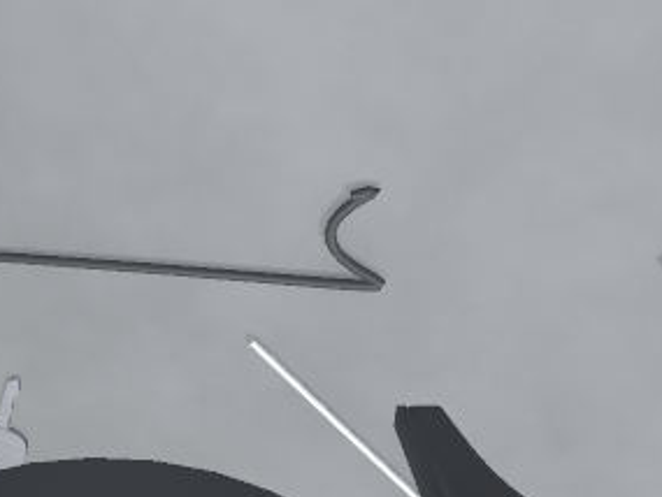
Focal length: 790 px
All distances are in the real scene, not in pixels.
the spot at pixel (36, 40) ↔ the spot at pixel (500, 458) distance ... 24 centimeters
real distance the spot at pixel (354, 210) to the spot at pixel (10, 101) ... 13 centimeters
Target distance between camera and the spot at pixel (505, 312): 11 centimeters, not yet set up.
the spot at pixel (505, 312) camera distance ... 30 centimeters
